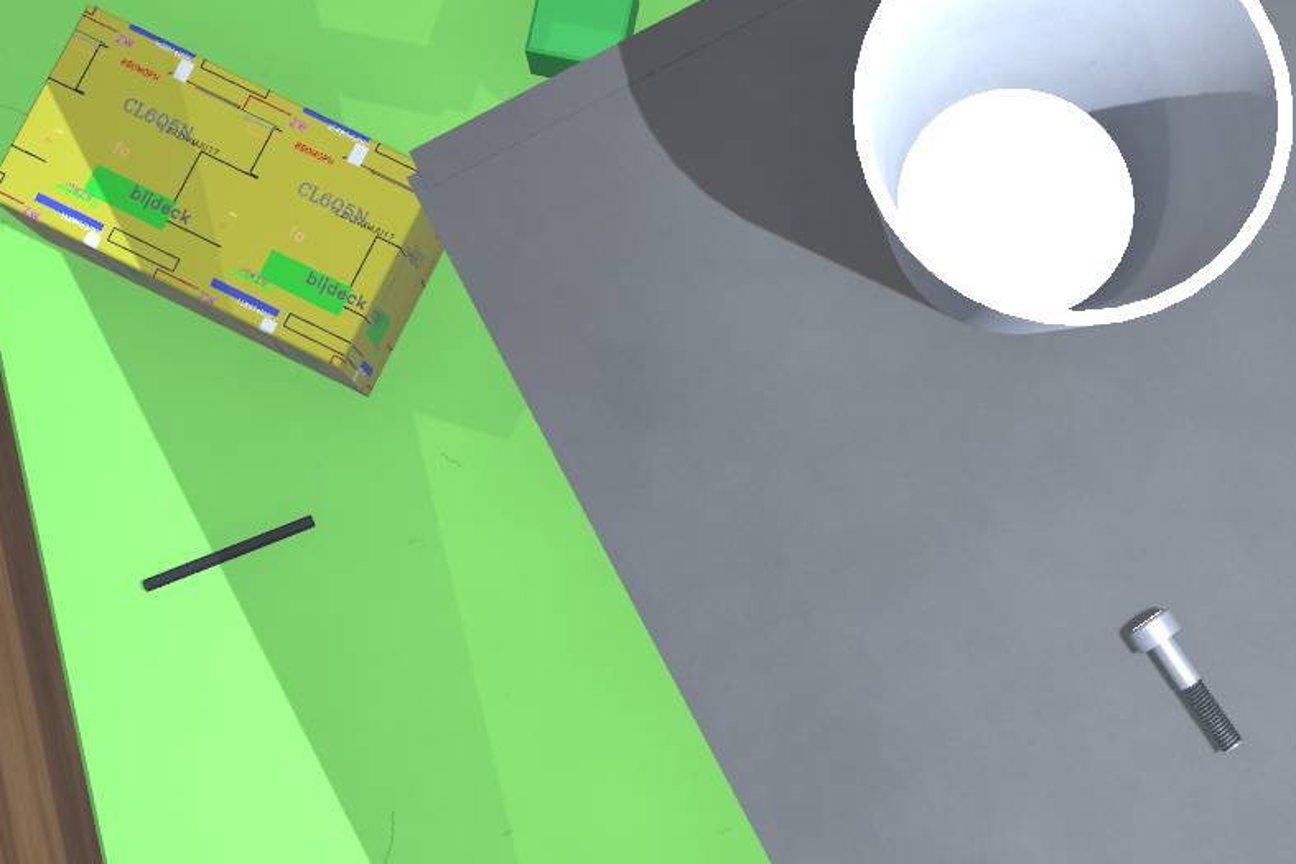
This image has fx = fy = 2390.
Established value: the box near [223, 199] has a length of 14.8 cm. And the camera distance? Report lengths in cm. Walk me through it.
True size = 14.8 cm, as given
Edges: (35, 104), (421, 293)
Size in pixels = sqrt((421 - 35)^2 + (293 - 104)^2) = 430 px
Depth = focal length * true size / size in pixels = 2390 * 14.8 / 430 = 82.3 cm
